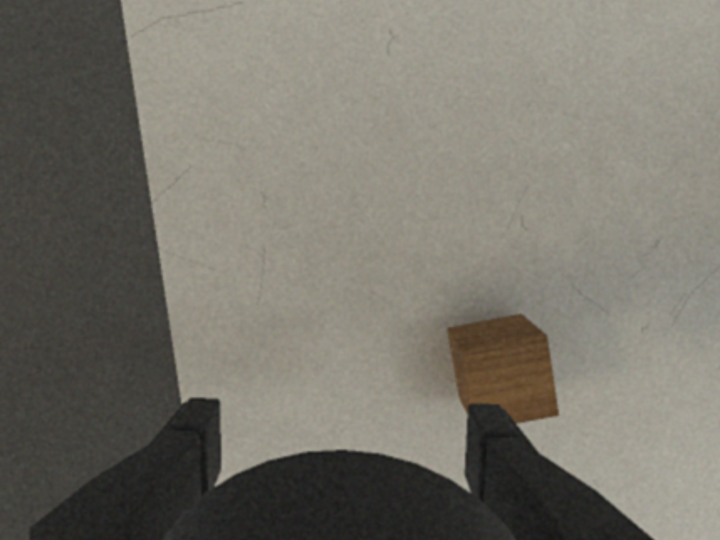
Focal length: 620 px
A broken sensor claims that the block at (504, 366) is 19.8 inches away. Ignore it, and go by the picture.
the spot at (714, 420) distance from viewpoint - 10.6 inches
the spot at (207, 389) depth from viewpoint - 10.2 inches
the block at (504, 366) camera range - 9 inches
